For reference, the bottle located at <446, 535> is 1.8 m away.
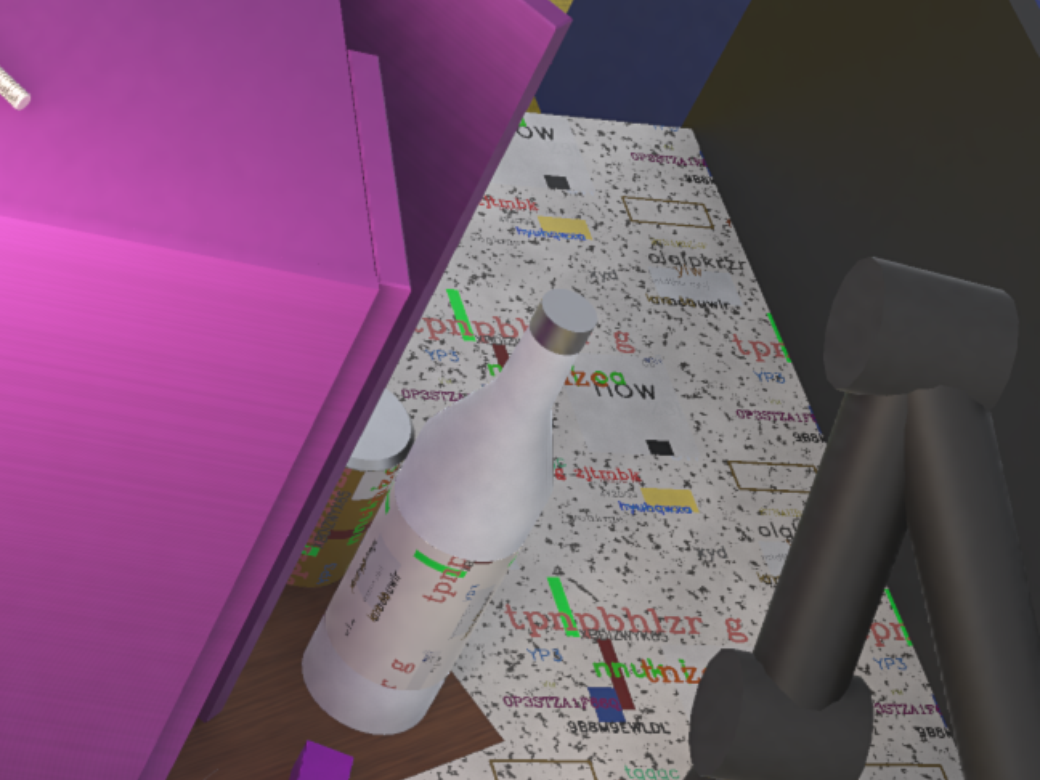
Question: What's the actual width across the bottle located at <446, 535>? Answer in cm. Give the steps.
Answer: Distance from the camera: about 180.0 cm (as stated)
Edge pixels: (398, 473), (522, 544)
Size in pixels = sqrt((522 - 398)^2 + (544 - 473)^2) = 143 px
Focal length: about 3400 px
Actual size = distance from the camera * size in pixels / focal length = 180.0 * 143 / 3400 = 7.6 cm
